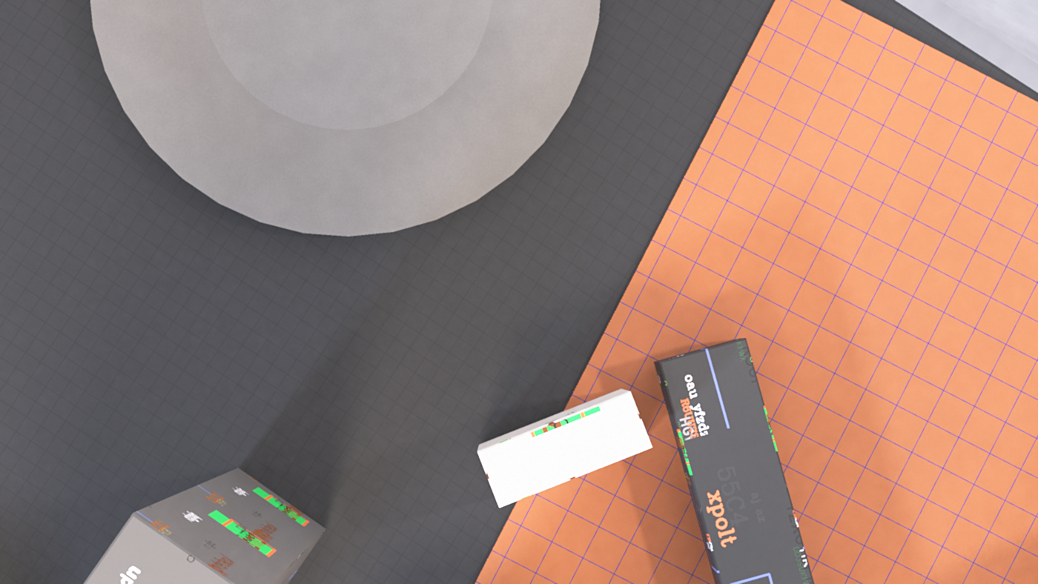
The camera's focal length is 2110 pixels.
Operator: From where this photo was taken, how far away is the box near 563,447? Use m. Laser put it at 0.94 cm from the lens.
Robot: About 0.941 m, going by the photo. Is 0.94 cm a typo?
